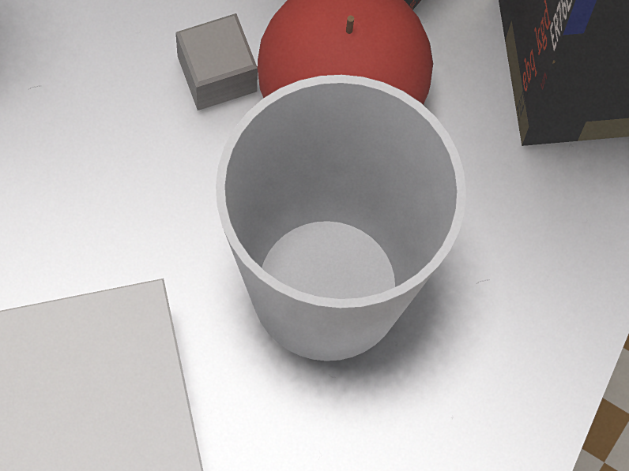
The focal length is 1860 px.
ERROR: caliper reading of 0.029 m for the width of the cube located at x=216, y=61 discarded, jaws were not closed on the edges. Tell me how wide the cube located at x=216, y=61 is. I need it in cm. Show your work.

Distance from the camera ≈ 72.4 cm
Endpoints: (183, 72), (250, 50)
Size in the image = √((250 − 183)² + (72 − 50)²) = 71 px
True size = distance from the camera × size in the image / focal length = 72.4 × 71 / 1860 = 2.8 cm
